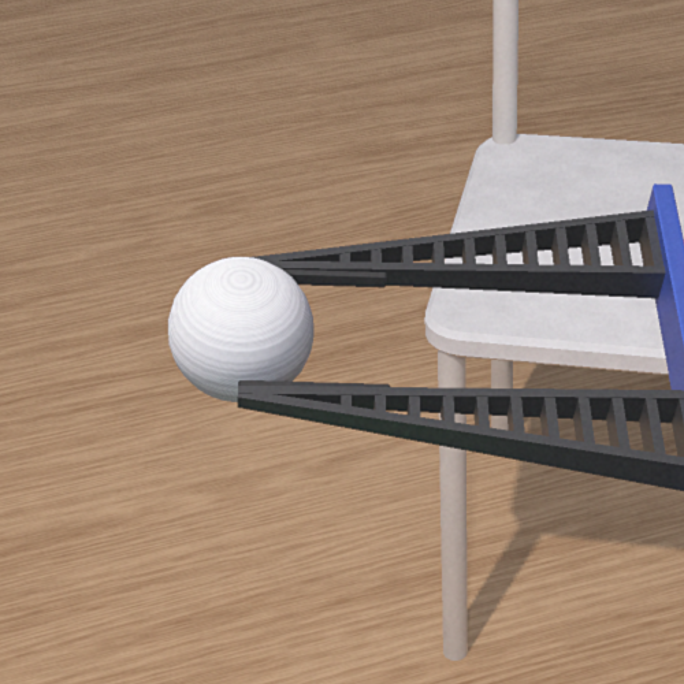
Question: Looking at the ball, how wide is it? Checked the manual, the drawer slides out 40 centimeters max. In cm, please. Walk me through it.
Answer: Distance from the camera ≈ 43.4 cm
Edge pixels: (173, 351), (307, 301)
Apparent size = √((307 - 173)² + (351 - 301)²) = 143 px
Focal length ≈ 1620 px
Real size = distance from the camera · apparent size / focal length = 43.4 · 143 / 1620 = 3.8 cm
